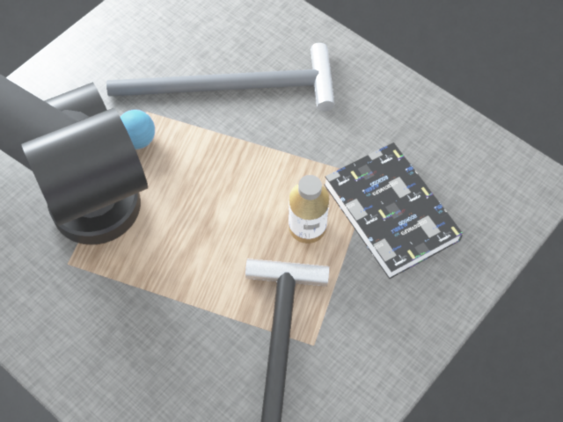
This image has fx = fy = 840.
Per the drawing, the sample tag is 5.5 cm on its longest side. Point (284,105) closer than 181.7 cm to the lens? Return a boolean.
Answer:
true
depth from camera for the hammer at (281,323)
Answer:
Somewhere near 107.4 cm.
